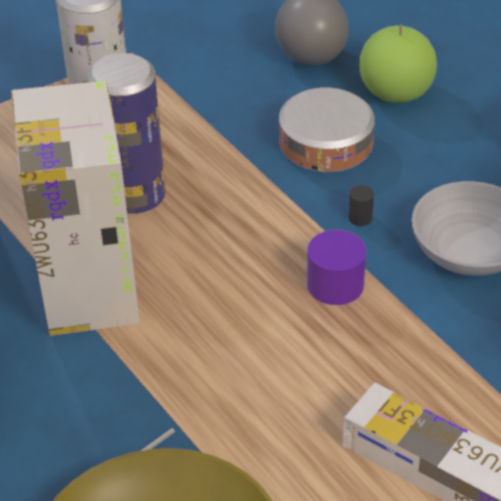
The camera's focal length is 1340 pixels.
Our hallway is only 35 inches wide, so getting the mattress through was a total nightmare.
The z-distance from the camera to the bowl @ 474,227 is 45.2 inches.
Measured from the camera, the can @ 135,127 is 42.1 inches away.
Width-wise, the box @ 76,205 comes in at 2.7 inches.
